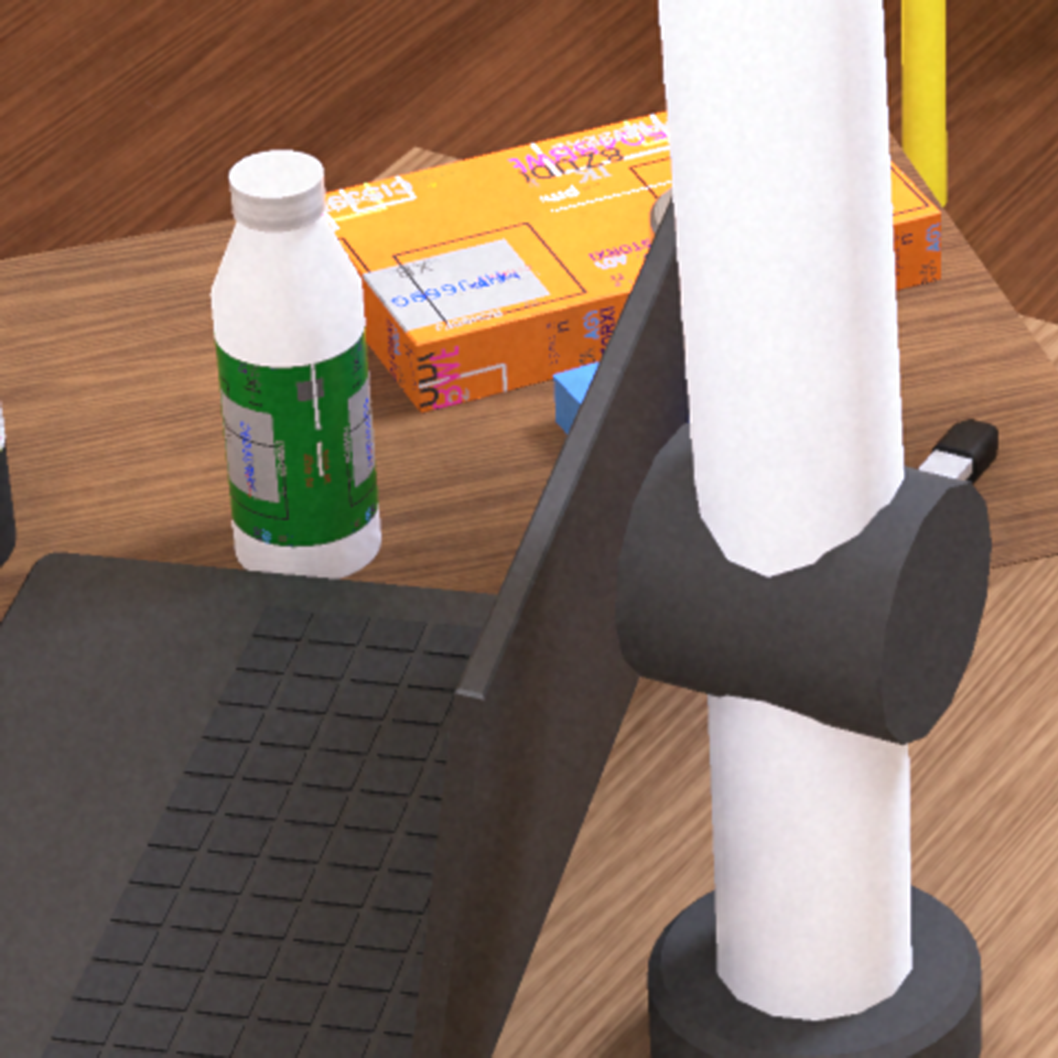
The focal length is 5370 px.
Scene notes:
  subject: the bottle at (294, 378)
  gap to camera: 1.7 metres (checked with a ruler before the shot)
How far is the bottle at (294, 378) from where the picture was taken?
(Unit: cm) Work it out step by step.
Distance from the camera = 170.0 cm (given)
There's nothing to calculate: the depth is 170.0 cm.
